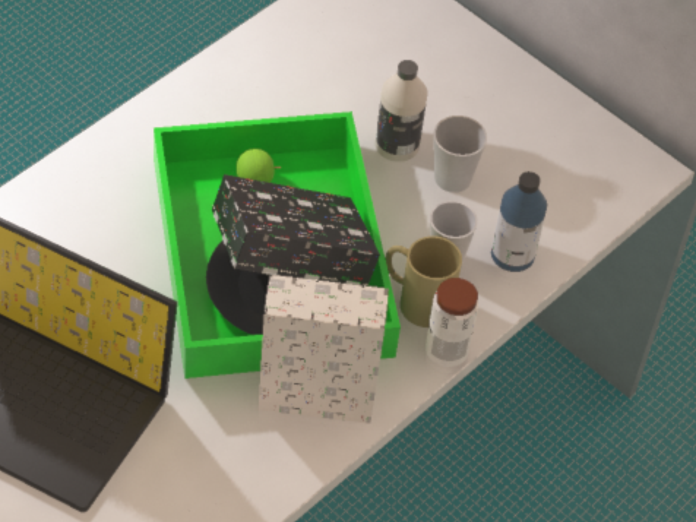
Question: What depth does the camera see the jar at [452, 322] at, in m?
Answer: 2.67

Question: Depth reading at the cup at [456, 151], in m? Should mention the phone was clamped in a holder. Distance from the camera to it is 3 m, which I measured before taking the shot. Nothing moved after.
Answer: 3

